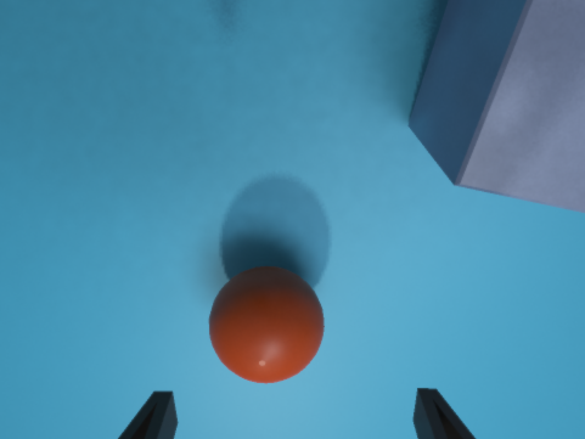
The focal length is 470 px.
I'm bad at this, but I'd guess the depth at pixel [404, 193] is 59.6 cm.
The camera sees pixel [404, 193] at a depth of 16.2 cm.
